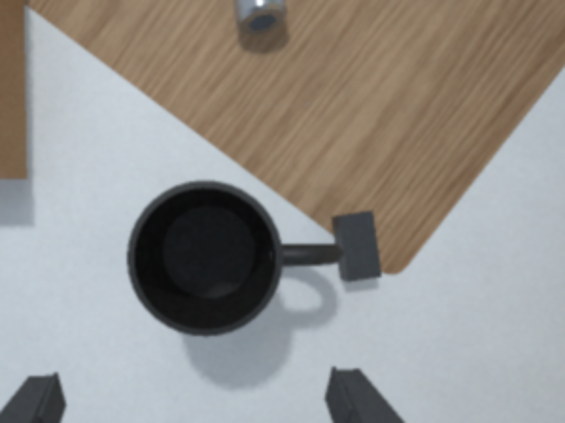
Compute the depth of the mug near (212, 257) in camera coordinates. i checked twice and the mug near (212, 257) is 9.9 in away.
9.9 in
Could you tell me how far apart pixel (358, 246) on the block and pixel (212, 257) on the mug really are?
around 3.6 in
